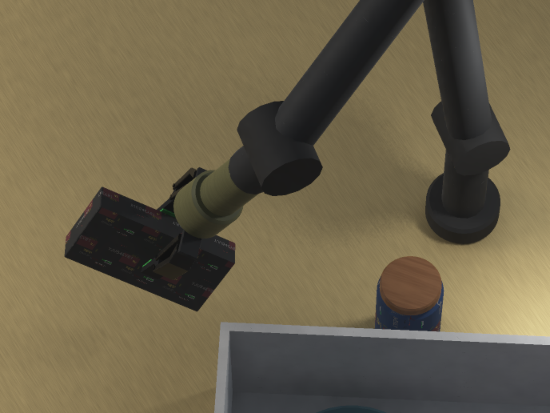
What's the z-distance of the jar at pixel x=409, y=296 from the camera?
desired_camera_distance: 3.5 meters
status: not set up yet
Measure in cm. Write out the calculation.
Real size ~ 7.8 cm
Edge pixels: (377, 291), (443, 294)
Size in pixels = sqrt((443 - 377)**2 + (294 - 291)**2) = 66 px
Focal length ~ 2820 px
Depth = focal length * real size / size in pixels = 2820 * 7.8 / 66 = 333.3 cm
